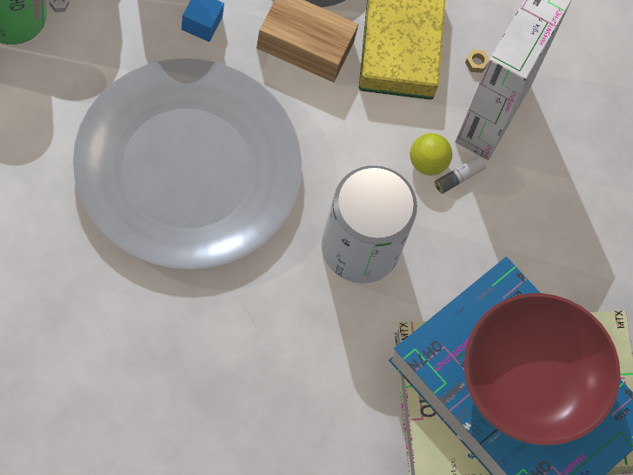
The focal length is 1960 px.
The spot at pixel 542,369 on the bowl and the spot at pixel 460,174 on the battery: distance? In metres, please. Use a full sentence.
The distance from the spot at pixel 542,369 on the bowl to the spot at pixel 460,174 on the battery is 0.22 meters.
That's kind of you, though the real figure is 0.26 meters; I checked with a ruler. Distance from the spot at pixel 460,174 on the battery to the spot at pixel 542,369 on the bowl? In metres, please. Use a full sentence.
A straight line from the spot at pixel 542,369 on the bowl to the spot at pixel 460,174 on the battery would be 0.26 meters long.
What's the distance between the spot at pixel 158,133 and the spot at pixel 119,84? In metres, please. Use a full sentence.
Taking depth into account, the spot at pixel 158,133 and the spot at pixel 119,84 are 0.07 meters apart.
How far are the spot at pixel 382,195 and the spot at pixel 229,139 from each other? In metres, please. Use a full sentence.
As the crow flies, the spot at pixel 382,195 to the spot at pixel 229,139 is 0.23 meters.
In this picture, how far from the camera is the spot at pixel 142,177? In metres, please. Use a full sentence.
Measured from the camera, the spot at pixel 142,177 is 2.14 meters away.
